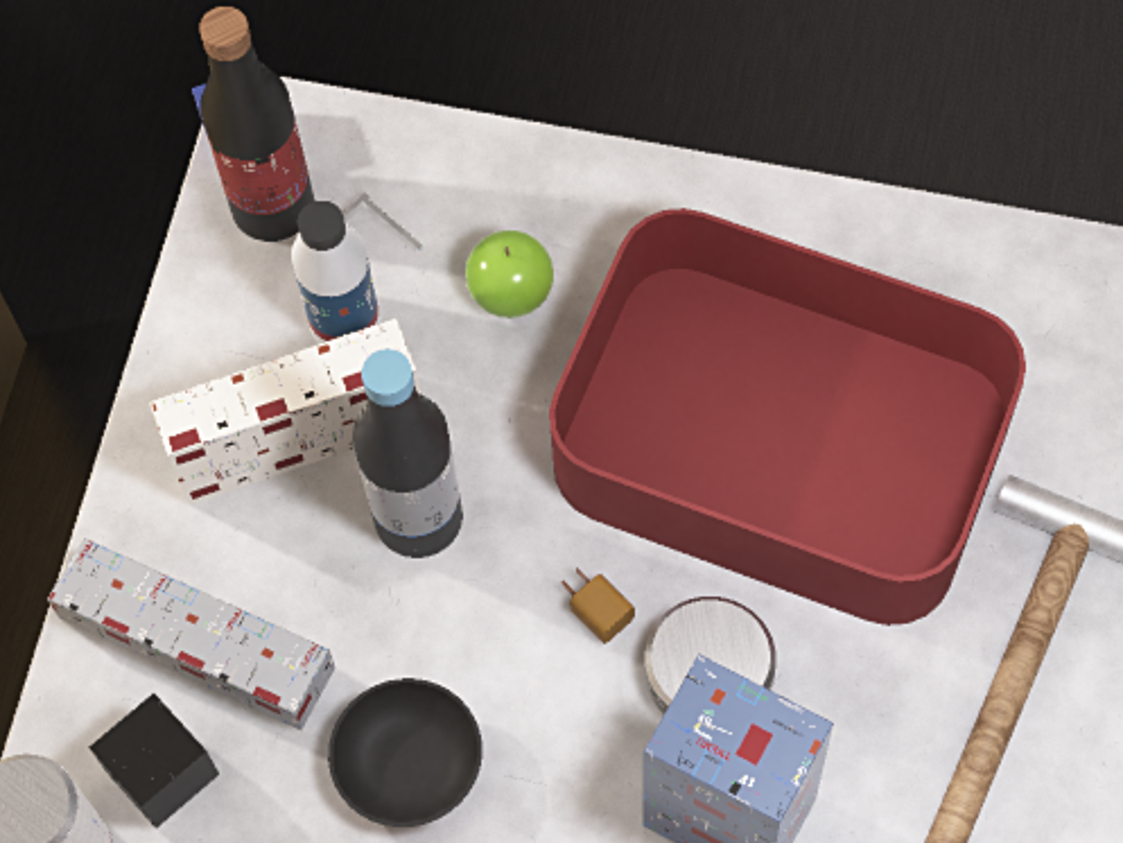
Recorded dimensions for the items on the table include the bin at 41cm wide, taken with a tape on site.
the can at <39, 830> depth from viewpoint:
209cm
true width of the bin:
41cm
